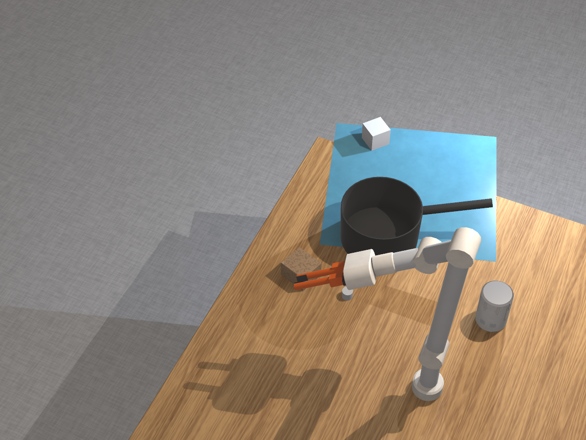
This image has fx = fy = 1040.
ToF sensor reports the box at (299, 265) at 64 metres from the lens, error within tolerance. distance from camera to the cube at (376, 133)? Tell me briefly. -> Close to 2.77 metres.
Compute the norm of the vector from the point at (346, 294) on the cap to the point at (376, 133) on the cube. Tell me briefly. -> Looks like 0.51 metres.
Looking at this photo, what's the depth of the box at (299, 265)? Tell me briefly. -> 64 metres can't be right. It looks like about 2.5 metres.
